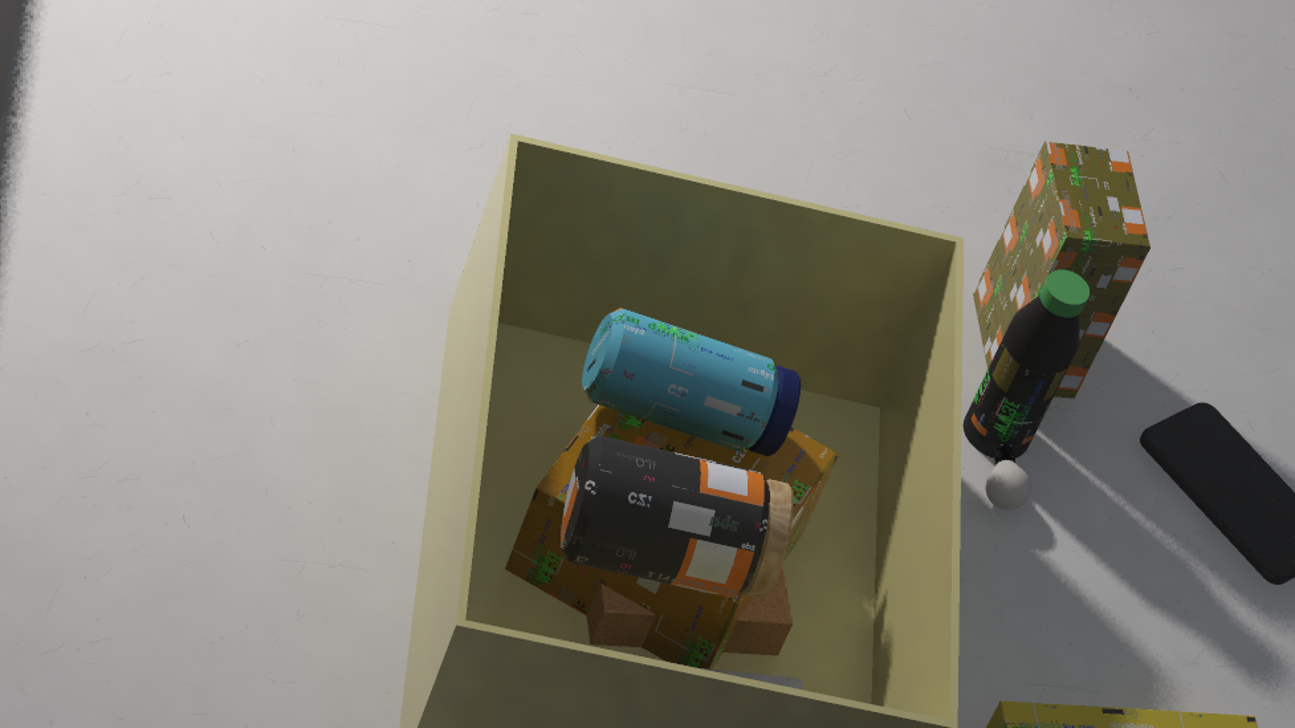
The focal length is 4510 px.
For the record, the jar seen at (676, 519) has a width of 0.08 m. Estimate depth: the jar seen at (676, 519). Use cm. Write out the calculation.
Actual size = 8.0 cm (from the question)
Endpoints: (663, 582), (691, 457)
Size in the image = √((691 - 663)² + (582 - 457)²) = 128 px
Distance = focal length · actual size / size in the image = 4510 · 8.0 / 128 = 281.9 cm
